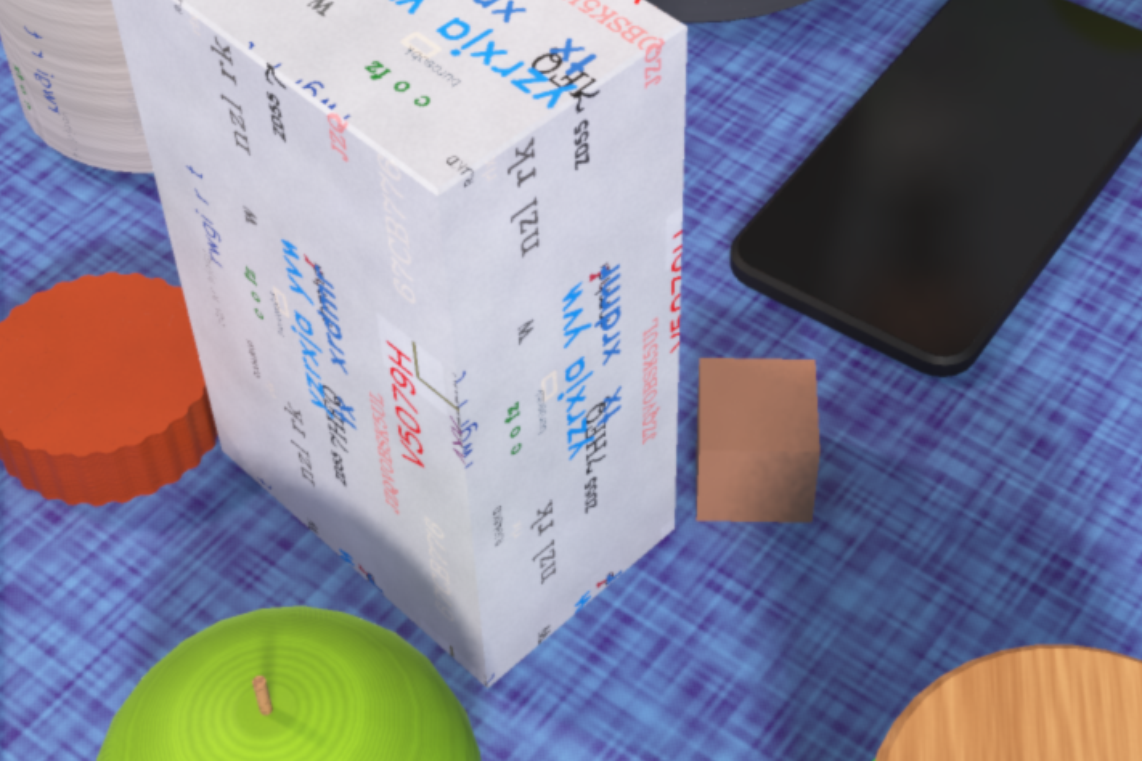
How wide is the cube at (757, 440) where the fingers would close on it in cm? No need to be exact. Roughly 3 centimetres.
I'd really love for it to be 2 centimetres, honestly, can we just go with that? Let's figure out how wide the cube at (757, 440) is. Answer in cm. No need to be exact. Something like 3 centimetres.
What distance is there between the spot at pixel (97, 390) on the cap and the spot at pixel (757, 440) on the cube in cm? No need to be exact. The distance is about 17 centimetres.
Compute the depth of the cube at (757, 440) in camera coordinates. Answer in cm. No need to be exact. Looks like 48 centimetres.
